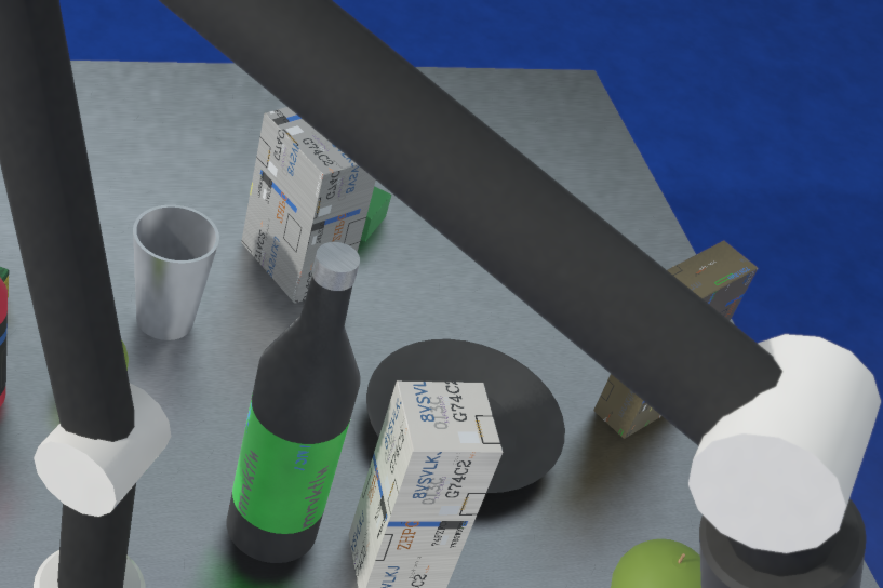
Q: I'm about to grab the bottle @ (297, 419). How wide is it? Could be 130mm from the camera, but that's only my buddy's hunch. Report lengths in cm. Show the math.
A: Distance from the camera ≈ 105.3 cm
Edge pixels: (253, 392), (352, 412)
Apparent size = √((352 − 253)² + (412 − 392)²) = 101 px
Focal length ≈ 1450 px
Real size = distance from the camera × apparent size / focal length = 105.3 × 101 / 1450 = 7.3 cm
